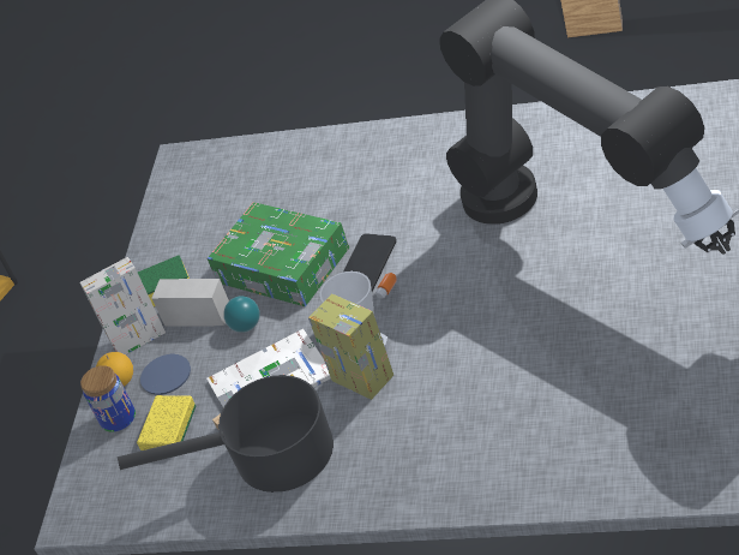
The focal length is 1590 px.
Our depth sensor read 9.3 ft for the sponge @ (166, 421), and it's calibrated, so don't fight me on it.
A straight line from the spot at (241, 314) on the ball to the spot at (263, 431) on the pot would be 0.8 ft long.
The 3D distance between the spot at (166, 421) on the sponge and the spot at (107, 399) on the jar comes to 0.4 ft.
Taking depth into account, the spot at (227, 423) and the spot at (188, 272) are 1.7 ft apart.
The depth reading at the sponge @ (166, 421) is 9.3 ft.
